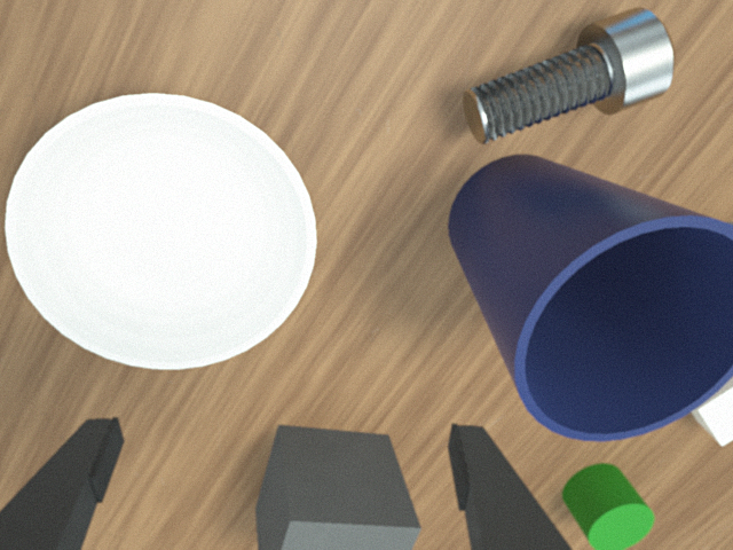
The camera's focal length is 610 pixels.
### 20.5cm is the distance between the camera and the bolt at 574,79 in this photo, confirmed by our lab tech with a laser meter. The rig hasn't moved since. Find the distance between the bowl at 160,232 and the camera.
The camera is 21.9cm from the bowl at 160,232.

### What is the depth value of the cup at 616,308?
That's 22.5cm.

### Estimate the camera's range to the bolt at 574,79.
It's 20.5cm away.

